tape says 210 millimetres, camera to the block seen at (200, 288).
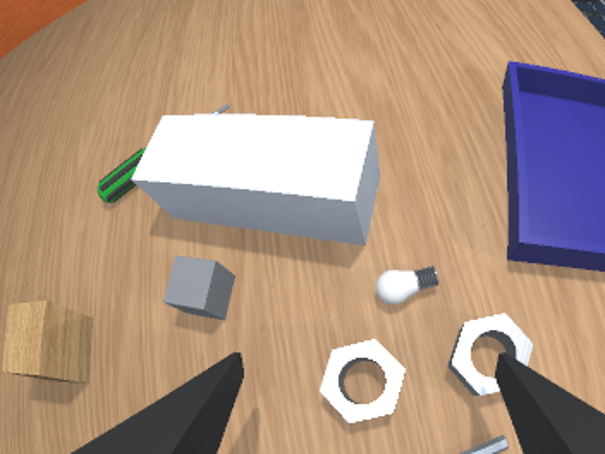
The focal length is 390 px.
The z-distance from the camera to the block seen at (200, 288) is 210 millimetres.
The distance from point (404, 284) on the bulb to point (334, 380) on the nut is 61 millimetres.
